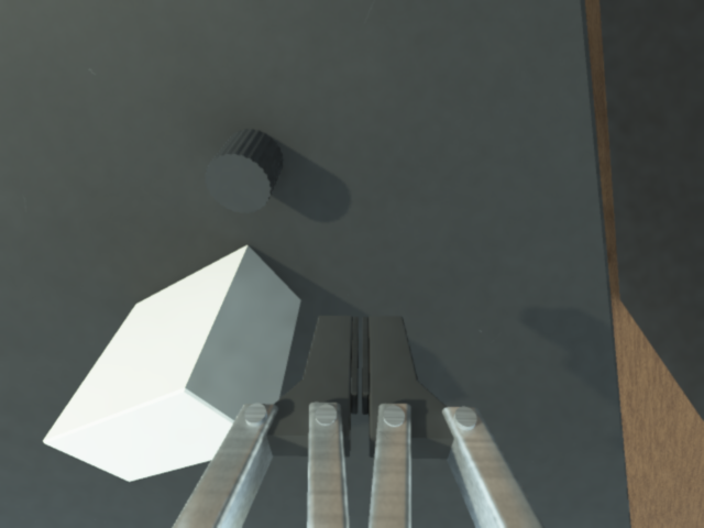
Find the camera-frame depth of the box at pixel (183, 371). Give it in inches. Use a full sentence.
Along the camera's viewing axis, the box at pixel (183, 371) is 5in out.
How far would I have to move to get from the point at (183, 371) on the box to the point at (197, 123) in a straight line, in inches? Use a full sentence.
A straight line from the point at (183, 371) on the box to the point at (197, 123) would be 4in long.
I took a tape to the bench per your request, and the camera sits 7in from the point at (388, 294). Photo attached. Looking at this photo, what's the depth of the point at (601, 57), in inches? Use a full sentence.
The camera sees the point at (601, 57) at a depth of 30in.
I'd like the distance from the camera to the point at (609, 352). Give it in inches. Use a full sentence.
The distance from the camera to the point at (609, 352) is 8in.
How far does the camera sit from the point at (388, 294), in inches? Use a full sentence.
The point at (388, 294) sits 7in from the camera.
